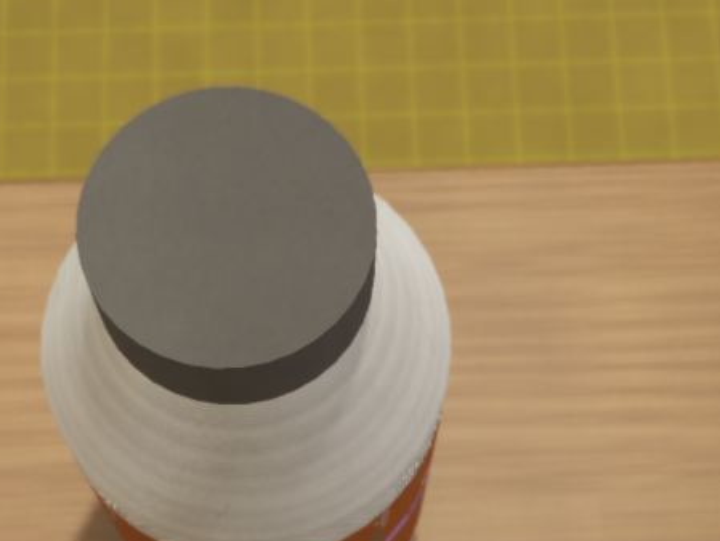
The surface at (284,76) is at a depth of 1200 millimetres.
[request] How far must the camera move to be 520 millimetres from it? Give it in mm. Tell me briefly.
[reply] That comes to 680 millimetres.
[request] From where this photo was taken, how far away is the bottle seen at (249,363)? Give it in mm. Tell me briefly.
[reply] The bottle seen at (249,363) has a depth from the camera of 170 millimetres.
